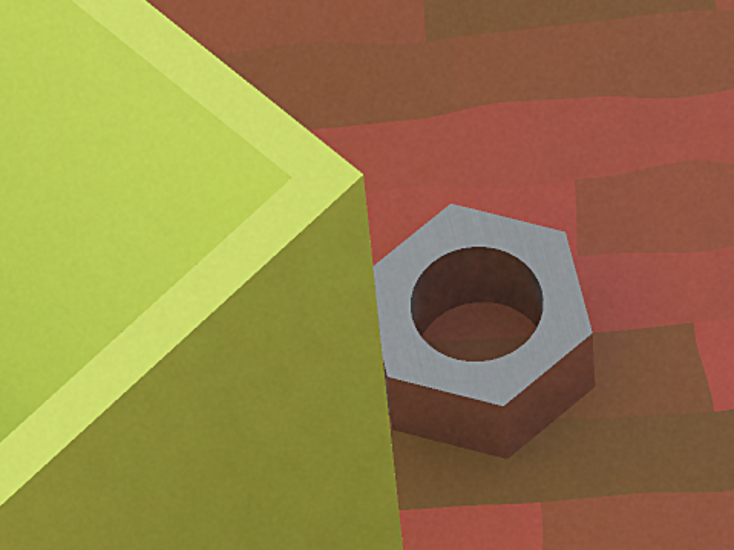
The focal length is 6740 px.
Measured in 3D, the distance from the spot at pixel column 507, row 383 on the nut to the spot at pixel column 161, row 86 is 21.4 cm.
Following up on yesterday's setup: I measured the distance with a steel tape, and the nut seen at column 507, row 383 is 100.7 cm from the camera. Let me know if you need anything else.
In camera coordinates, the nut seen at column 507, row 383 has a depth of 100.7 cm.
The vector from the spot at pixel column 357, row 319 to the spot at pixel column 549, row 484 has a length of 20.3 cm.
